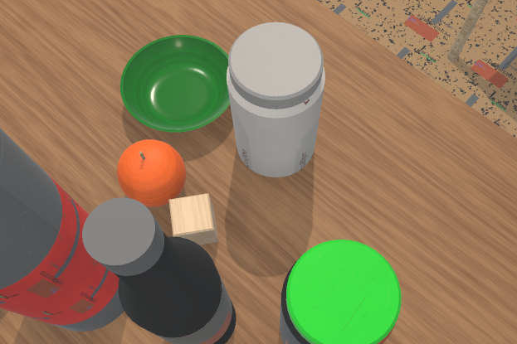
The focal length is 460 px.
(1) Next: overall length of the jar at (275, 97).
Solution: 5.4 inches.
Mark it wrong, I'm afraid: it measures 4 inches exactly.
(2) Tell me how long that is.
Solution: 4 inches.
